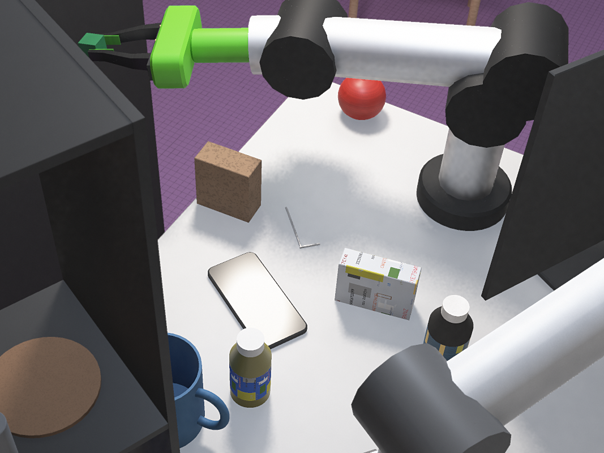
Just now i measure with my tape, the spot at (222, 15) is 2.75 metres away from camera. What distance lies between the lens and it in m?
2.75 metres.
